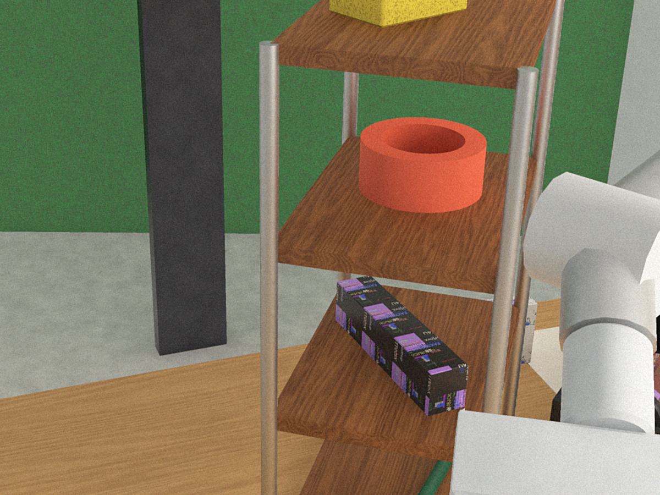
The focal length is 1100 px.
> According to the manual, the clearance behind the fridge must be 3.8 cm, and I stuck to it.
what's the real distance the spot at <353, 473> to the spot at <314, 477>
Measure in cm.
4.3
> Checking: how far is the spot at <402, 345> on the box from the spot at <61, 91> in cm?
276.7
